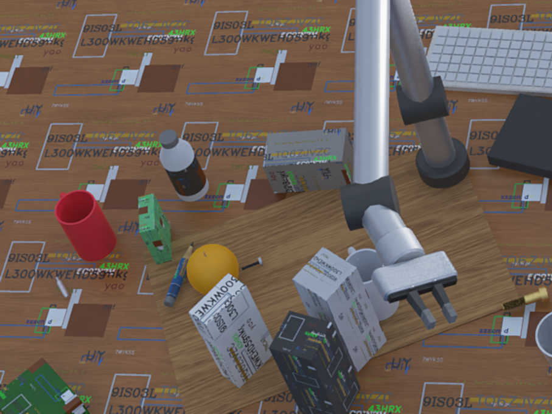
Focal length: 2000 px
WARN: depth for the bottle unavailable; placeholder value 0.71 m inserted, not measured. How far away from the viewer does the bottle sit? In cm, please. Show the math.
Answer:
Actual size: about 5.4 cm
Endpoints: (166, 172), (196, 157)
Apparent size = sqrt((196 - 166)^2 + (172 - 157)^2) = 34 px
Distance from the camera = focal length * actual size / apparent size = 2000 * 5.4 / 34 = 317.6 cm
